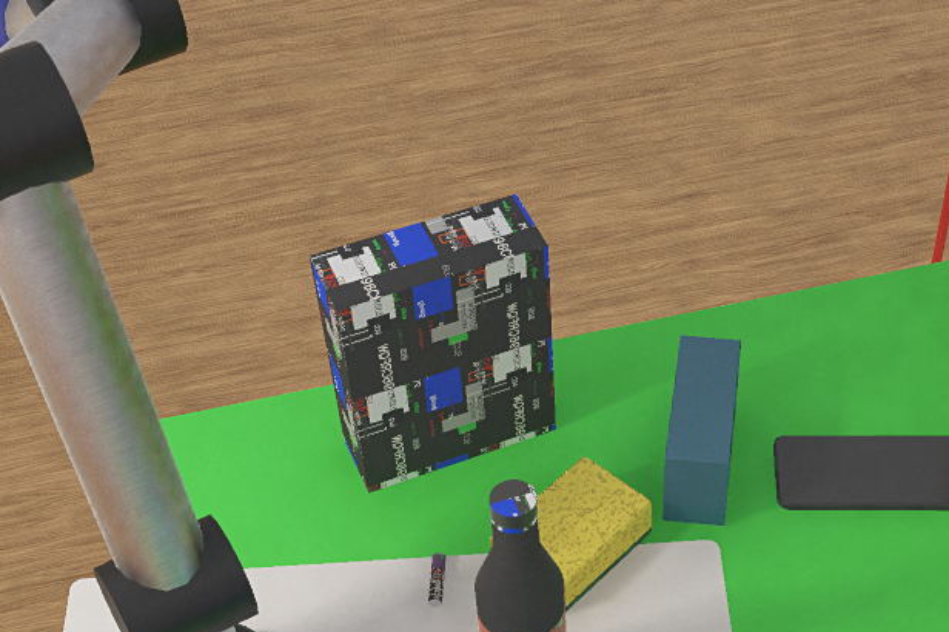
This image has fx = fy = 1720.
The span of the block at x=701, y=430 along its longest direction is 0.15 m.
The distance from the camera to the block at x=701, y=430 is 1.32 m.
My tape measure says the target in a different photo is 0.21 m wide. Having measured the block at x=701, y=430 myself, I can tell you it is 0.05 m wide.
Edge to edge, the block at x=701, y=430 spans 0.05 m.
